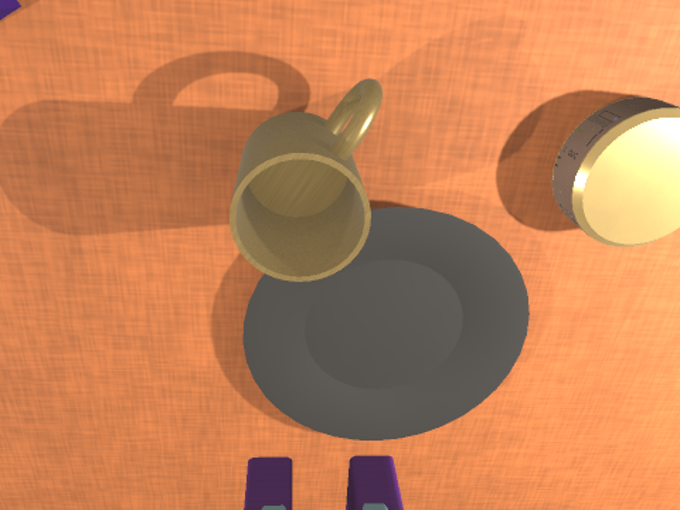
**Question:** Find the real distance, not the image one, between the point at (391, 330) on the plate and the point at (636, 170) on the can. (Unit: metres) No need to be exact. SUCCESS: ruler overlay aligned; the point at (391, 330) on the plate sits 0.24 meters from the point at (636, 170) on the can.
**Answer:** 0.24

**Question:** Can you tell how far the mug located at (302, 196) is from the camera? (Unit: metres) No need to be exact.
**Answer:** 0.44

